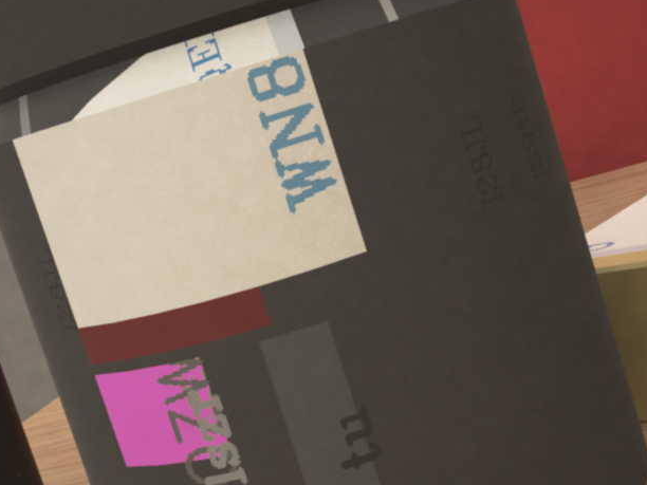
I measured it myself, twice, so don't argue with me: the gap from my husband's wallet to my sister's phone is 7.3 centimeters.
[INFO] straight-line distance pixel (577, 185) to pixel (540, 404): 36.4 centimeters
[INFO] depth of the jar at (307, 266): 16.5 centimeters
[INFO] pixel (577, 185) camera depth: 53.1 centimeters
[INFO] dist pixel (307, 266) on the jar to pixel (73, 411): 4.7 centimeters
